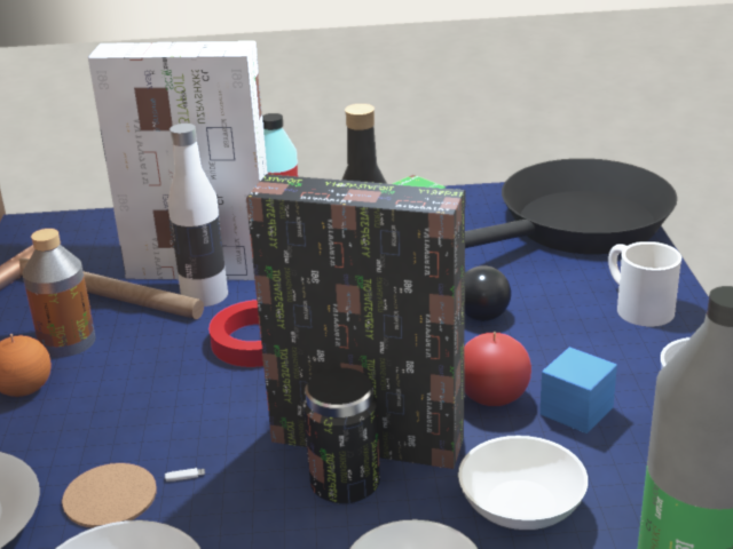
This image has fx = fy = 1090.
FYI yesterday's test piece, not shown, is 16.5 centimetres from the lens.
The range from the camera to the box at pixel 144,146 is 135.5 centimetres.
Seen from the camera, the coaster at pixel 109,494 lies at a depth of 107.2 centimetres.
